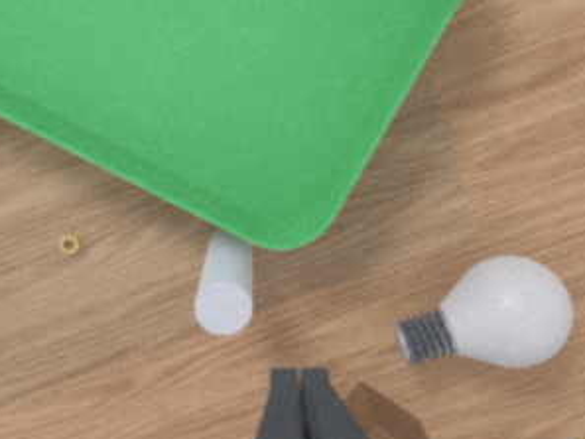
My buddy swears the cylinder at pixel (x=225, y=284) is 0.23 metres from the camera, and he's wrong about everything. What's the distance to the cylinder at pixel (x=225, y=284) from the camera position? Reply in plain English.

0.237 metres, roughly.

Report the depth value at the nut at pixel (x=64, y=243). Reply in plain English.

It's about 0.312 metres away.

